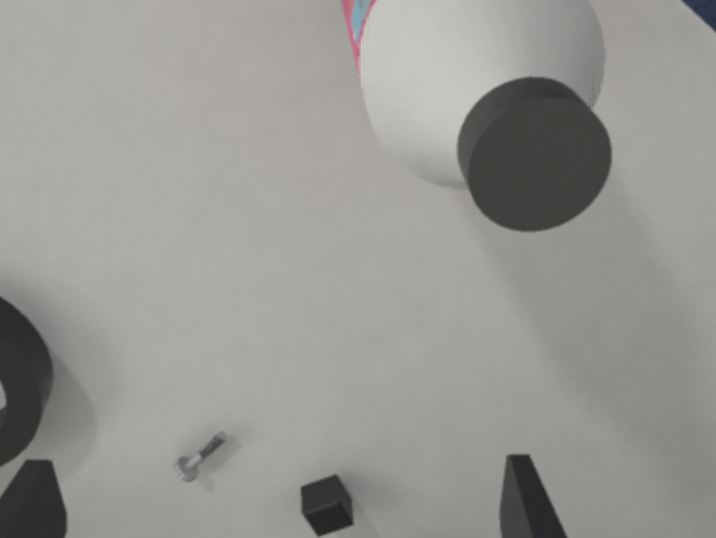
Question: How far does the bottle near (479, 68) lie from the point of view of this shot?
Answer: about 7.2 inches

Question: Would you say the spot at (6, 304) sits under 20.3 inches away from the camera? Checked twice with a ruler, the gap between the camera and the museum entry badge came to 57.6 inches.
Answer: yes

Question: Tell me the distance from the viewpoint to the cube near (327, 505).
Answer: about 17.6 inches

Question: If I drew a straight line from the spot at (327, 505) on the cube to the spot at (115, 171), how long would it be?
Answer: about 8.4 inches

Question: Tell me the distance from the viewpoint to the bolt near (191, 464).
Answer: about 17.3 inches

